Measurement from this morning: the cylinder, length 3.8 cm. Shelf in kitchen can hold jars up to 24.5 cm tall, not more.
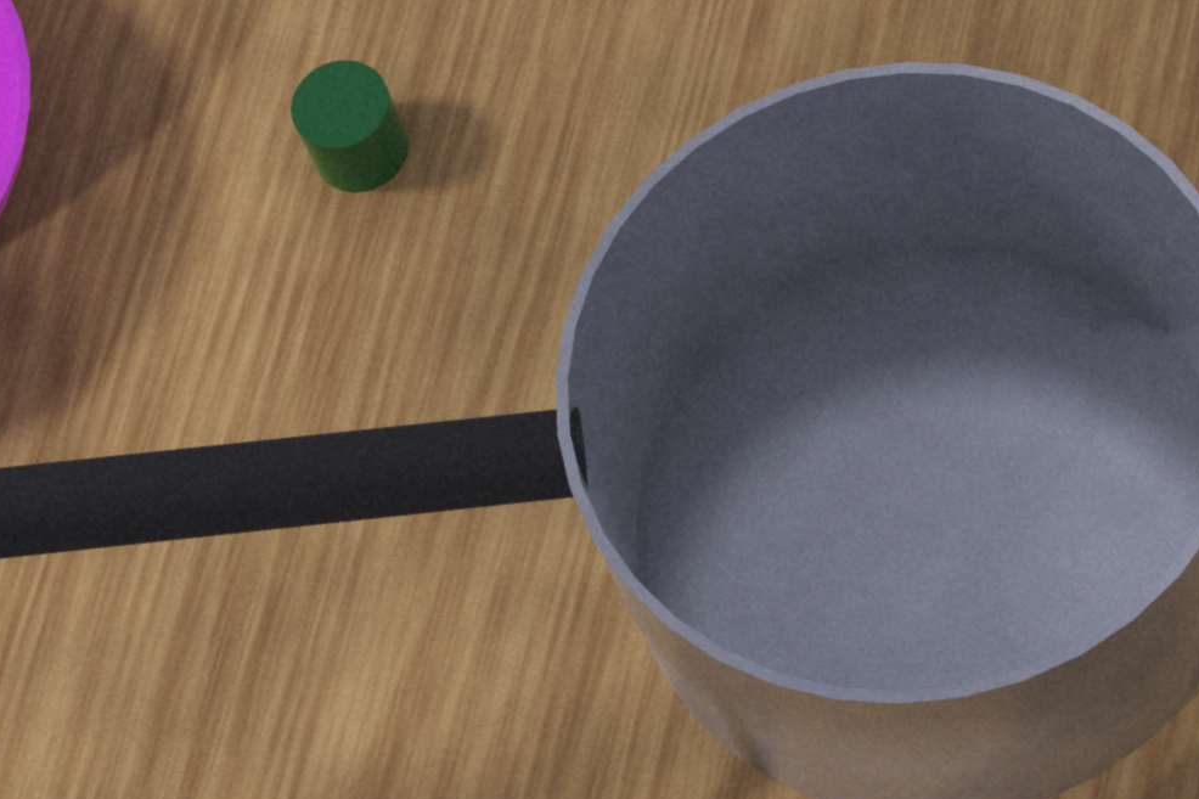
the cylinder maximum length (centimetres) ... 3.8
